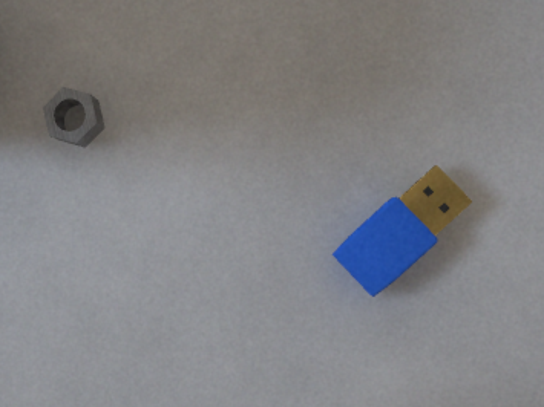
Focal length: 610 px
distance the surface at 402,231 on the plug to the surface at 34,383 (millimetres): 101
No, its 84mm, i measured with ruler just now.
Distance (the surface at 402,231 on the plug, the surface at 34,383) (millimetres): 84
